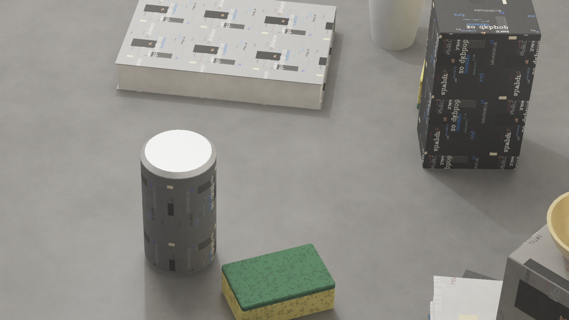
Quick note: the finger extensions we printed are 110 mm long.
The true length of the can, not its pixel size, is 133 mm.
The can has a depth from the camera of 1193 mm.
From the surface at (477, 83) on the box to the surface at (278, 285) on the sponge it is 284 mm.
